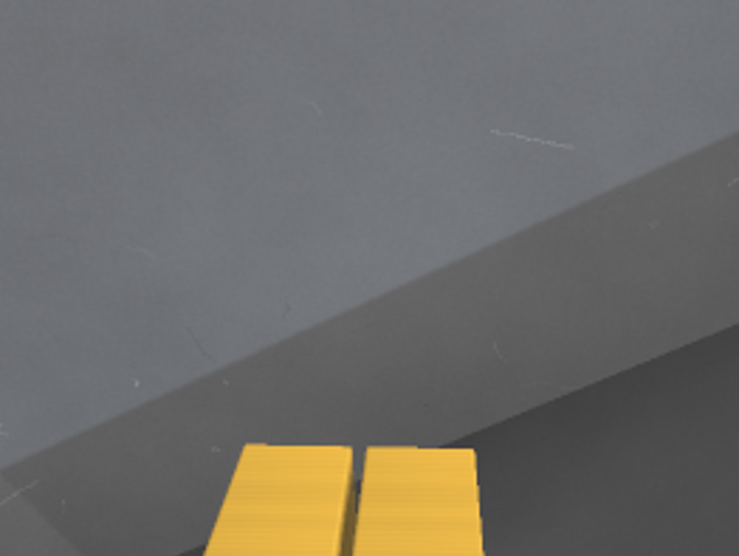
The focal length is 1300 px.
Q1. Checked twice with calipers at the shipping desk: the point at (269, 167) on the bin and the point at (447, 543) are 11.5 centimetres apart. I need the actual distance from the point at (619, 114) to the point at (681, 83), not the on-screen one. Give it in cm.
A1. Around 0.9 centimetres.

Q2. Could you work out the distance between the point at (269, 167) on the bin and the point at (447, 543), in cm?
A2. 11.5 centimetres.

